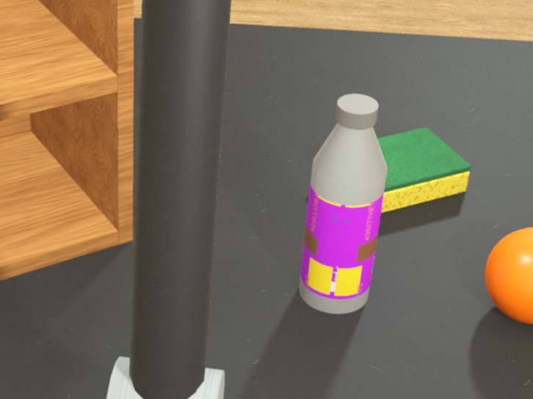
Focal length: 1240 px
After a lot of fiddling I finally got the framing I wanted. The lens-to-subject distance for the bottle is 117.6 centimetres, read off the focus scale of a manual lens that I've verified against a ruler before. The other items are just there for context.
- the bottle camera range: 117.6 centimetres
